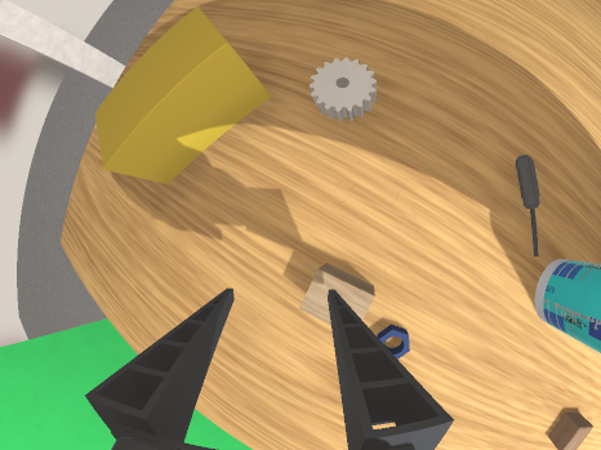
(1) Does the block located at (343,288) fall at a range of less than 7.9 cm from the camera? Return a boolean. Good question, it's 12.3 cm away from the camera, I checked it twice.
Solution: False
